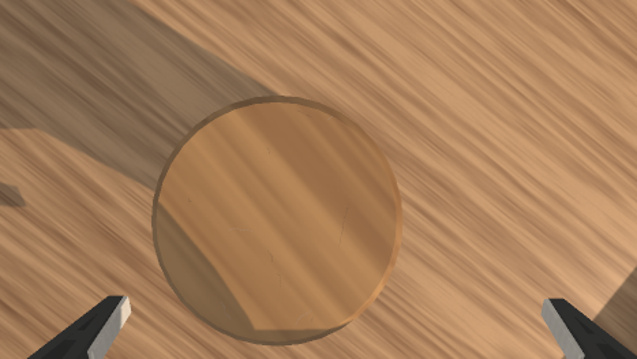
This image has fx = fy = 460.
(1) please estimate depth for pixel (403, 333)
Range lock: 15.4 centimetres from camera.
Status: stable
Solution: 15.4 centimetres
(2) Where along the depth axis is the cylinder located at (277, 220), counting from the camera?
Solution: Approximately 8.3 centimetres
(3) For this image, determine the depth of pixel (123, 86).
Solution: Approximately 15.2 centimetres
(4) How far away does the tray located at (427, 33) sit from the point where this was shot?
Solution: Approximately 14.8 centimetres
